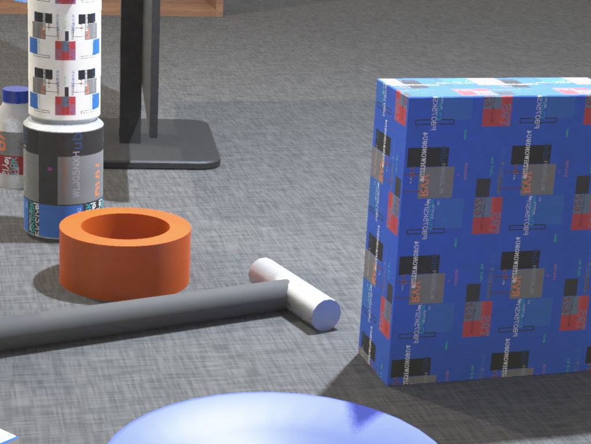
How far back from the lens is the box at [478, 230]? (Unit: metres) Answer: 0.955 meters
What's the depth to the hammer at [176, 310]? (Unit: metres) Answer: 1.049 meters
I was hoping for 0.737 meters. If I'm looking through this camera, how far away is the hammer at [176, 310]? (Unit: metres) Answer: 1.049 meters
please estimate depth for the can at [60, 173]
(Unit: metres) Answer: 1.23 meters
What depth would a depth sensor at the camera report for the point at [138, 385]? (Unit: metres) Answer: 0.951 meters
